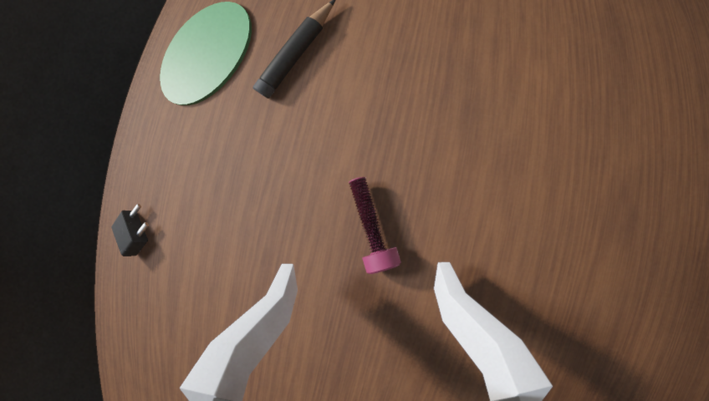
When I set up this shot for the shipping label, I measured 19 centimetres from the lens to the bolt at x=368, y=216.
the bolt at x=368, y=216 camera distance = 19 centimetres
